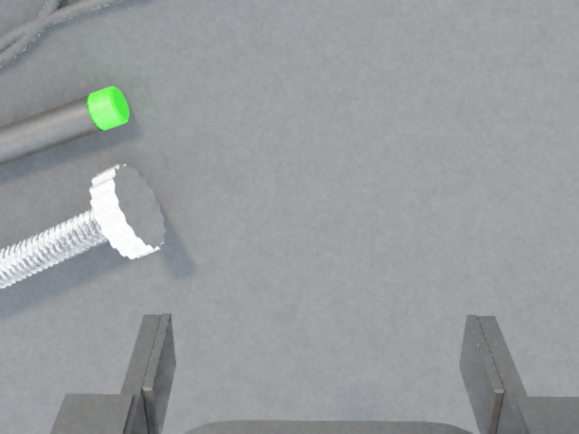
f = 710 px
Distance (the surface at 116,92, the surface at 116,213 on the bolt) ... 1.9 in
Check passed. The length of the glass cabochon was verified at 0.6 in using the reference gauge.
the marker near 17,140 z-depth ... 11.1 in
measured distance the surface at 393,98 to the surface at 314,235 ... 2.8 in
